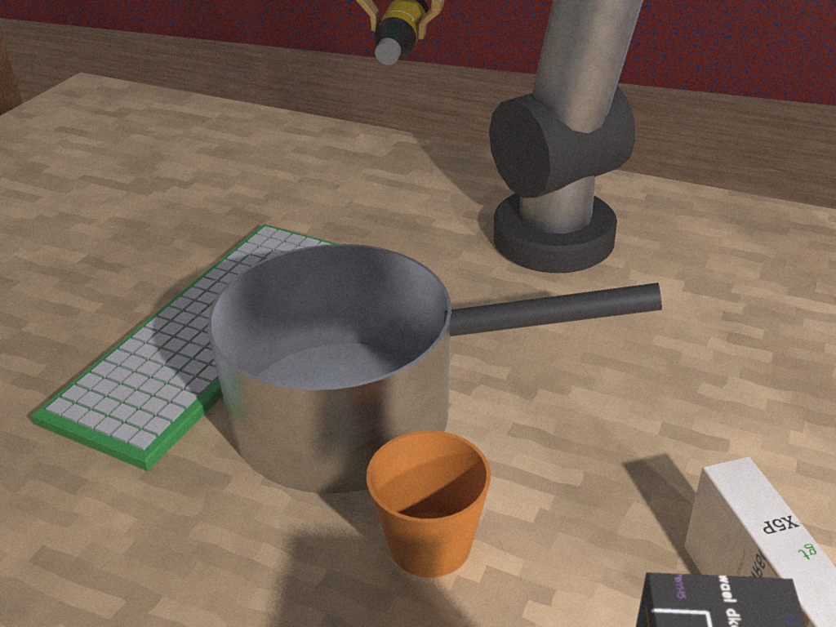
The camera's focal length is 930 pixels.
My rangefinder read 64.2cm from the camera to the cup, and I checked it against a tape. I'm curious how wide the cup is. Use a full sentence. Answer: The cup has a width of 7.3cm.
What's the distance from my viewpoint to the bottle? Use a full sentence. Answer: The distance between the lens and the bottle is 102.4cm.
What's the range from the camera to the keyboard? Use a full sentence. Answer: The distance from the camera to the keyboard is 76.7cm.
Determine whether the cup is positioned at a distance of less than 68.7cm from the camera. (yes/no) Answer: Yes.
